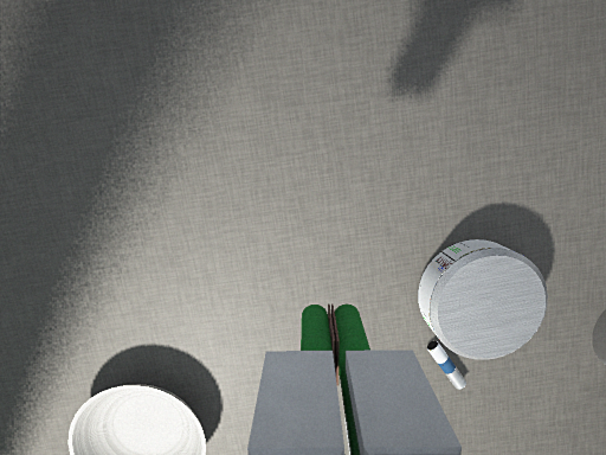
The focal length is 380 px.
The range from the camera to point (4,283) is 0.29 m.
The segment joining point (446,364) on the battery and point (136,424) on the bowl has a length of 0.26 m.
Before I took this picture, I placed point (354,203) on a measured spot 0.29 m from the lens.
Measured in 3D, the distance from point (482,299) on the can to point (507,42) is 0.18 m.
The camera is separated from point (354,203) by 0.29 m.
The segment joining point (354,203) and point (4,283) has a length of 0.28 m.
